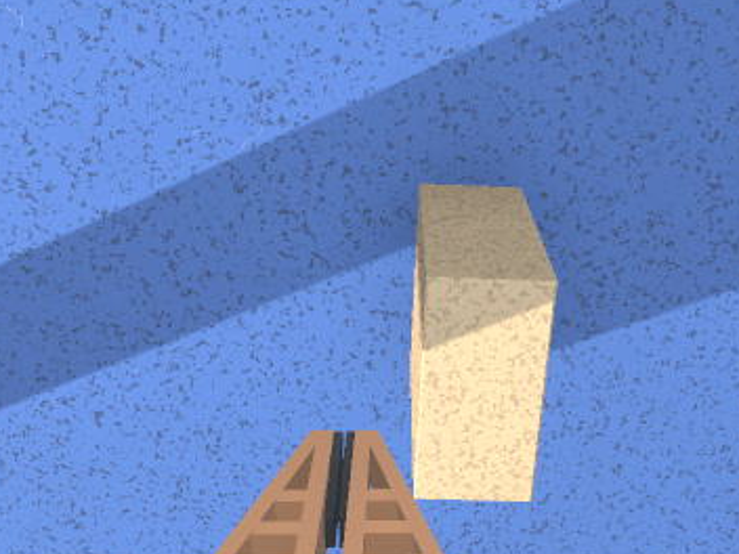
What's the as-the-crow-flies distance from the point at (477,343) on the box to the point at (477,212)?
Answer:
approx. 0.055 m
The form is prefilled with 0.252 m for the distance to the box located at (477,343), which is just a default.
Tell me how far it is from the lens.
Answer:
approx. 0.246 m
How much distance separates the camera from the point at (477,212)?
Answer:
approx. 0.285 m
